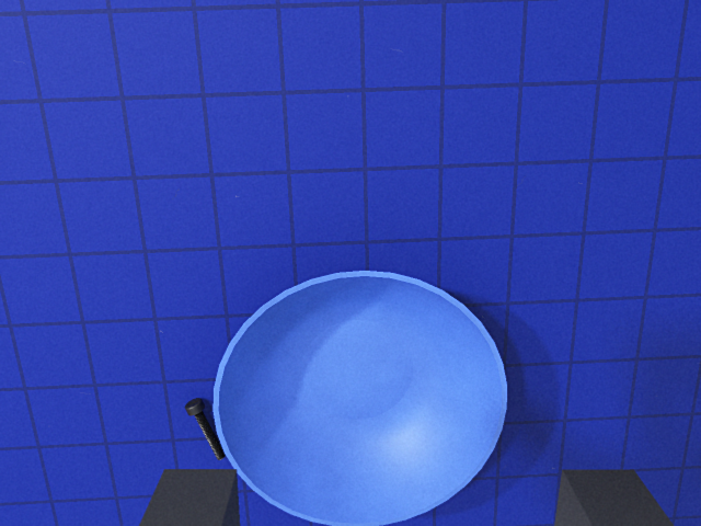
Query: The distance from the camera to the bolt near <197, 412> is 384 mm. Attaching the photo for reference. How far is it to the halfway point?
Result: 192 mm
